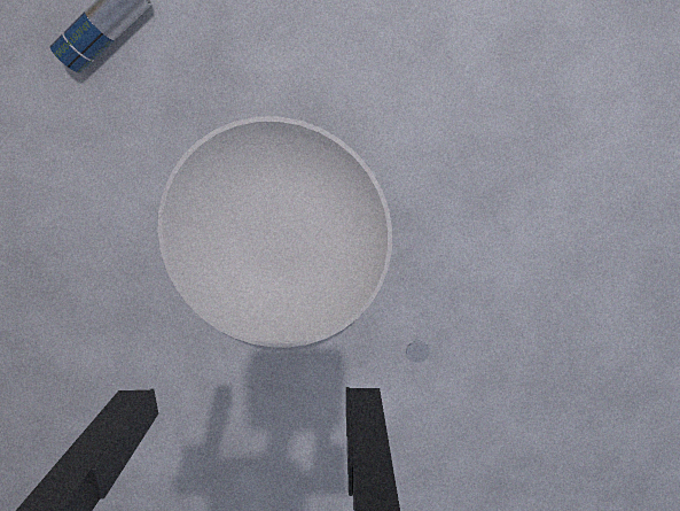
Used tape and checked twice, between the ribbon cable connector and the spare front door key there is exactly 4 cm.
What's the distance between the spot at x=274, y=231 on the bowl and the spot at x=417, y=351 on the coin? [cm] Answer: 15.6 cm
